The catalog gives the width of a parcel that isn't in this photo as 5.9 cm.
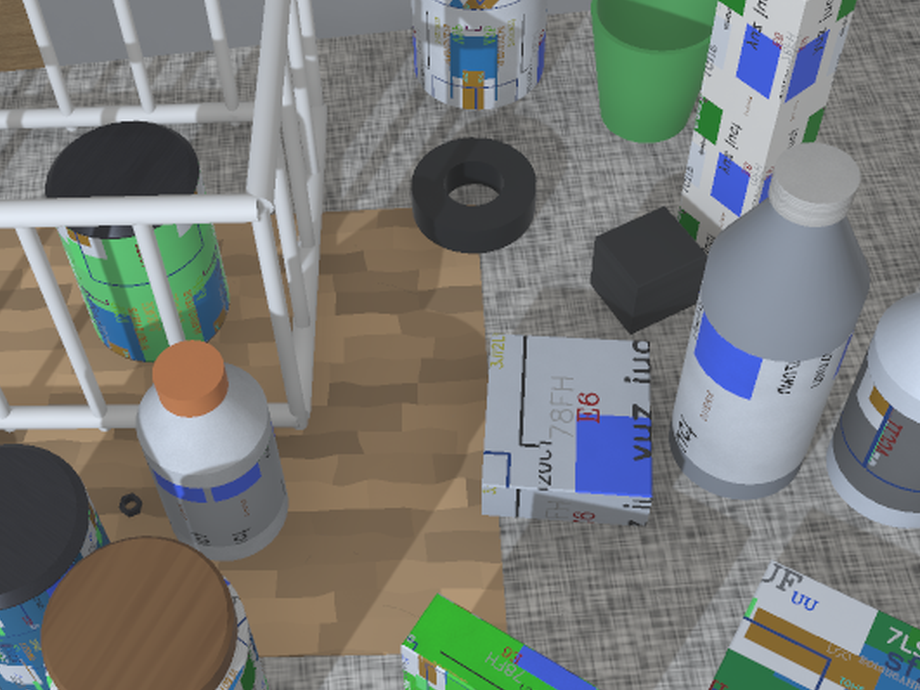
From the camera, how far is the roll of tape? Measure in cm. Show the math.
Actual size: about 6.5 cm
Edges: (413, 195), (534, 195)
Size in the image = 534 - 413 = 121 px
Focal length: about 1370 px
Depth = focal length * actual size / size in the image = 1370 * 6.5 / 121 = 73.6 cm
